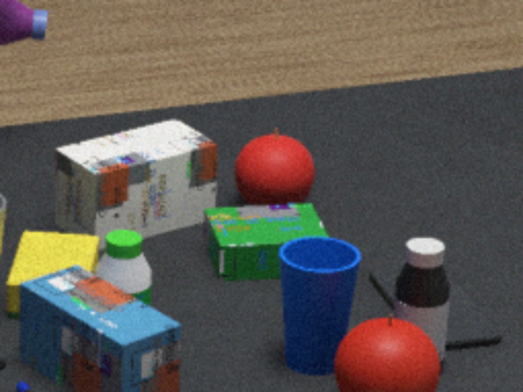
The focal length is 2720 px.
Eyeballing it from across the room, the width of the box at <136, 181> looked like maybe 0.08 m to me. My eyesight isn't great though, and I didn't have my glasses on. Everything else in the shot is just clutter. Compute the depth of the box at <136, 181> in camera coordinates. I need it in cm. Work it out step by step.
Real size ~ 10.0 cm
Endpoints: (123, 132), (149, 237)
Size in the image = sqrt((149 - 123)**2 + (237 - 132)**2) = 108 px
Distance from the camera = focal length * real size / size in the image = 2720 * 10.0 / 108 = 251.9 cm
